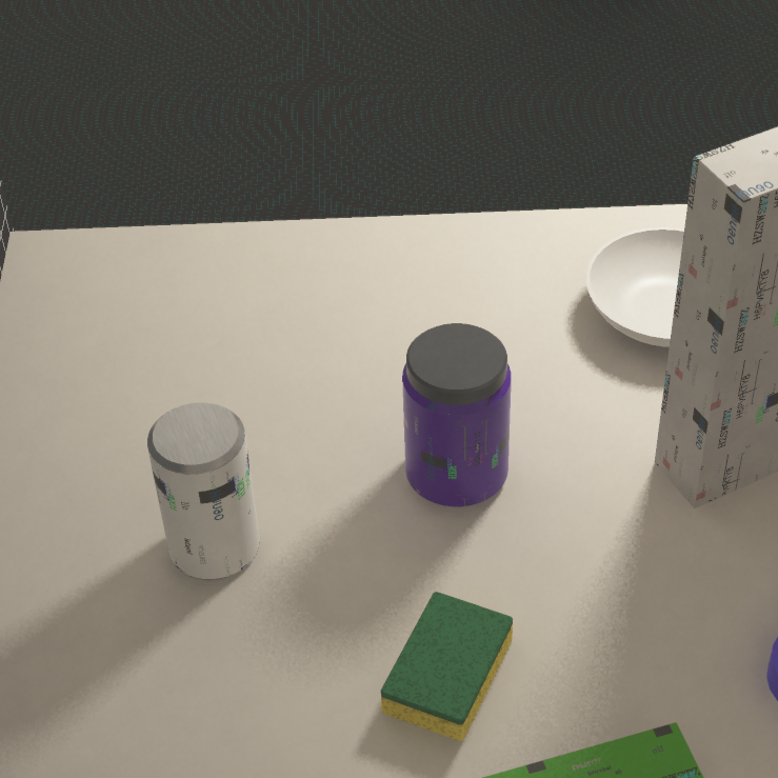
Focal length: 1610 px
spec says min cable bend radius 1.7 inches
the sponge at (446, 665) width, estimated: 2.5 inches
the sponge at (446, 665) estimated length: 3.7 inches
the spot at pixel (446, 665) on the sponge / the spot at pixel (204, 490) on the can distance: 7.9 inches
